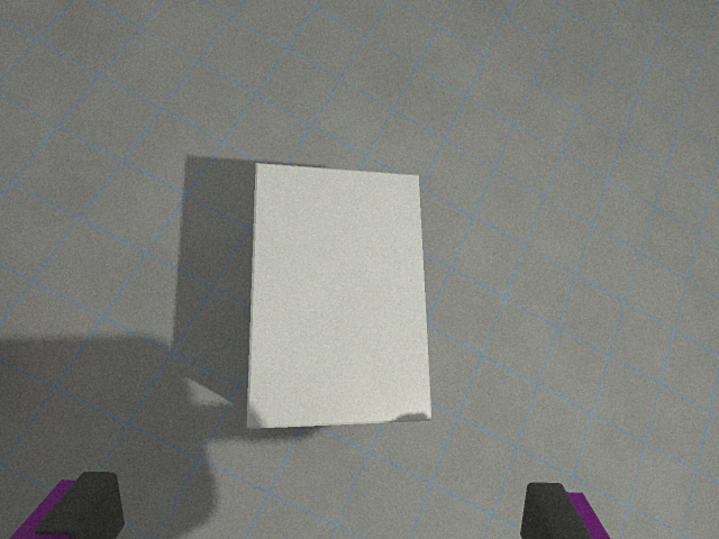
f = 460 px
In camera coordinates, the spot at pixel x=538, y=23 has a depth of 310 mm.
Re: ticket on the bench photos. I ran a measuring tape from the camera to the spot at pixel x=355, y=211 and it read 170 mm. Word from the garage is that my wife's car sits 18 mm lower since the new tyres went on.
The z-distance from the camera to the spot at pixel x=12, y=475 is 188 mm.
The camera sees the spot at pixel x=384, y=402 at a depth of 156 mm.
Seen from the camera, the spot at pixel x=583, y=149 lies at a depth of 288 mm.
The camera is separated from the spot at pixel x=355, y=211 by 170 mm.
